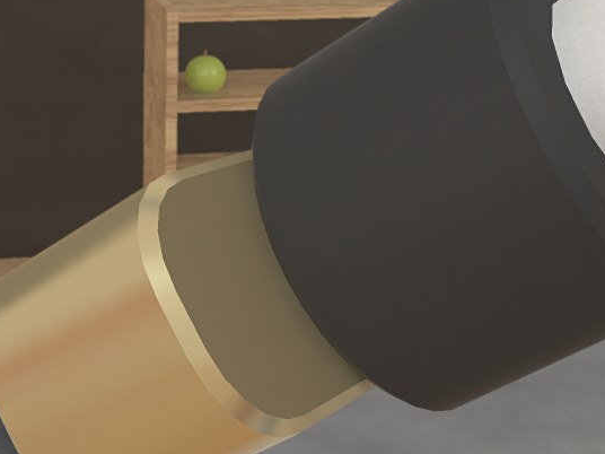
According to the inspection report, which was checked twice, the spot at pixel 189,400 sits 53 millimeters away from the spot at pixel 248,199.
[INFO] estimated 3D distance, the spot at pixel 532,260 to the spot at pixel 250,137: 3716 millimeters
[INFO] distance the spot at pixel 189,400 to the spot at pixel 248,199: 53 millimeters
